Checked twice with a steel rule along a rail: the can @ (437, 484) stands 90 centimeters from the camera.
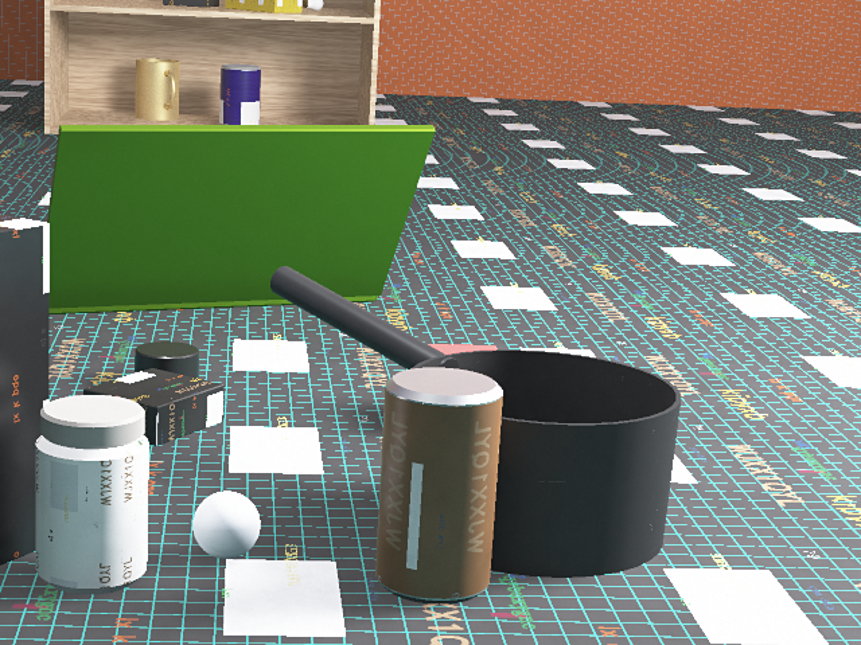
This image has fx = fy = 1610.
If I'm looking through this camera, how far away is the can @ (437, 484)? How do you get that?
Distance from the camera ≈ 90.0 cm (as stated)
There's nothing to calculate: the depth is 90.0 cm.
